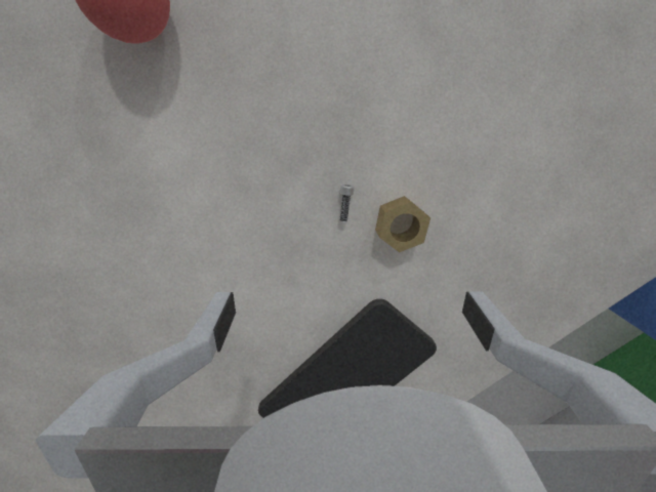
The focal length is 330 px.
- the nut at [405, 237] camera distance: 23.4 centimeters
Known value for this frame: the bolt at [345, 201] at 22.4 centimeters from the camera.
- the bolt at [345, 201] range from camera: 22.4 centimeters
